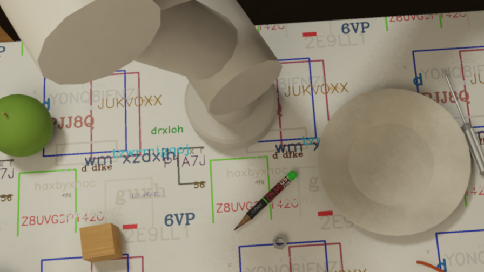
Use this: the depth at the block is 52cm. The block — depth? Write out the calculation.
Depth = 52.0 cm, as given
There's nothing to calculate: the depth is 52.0 cm.
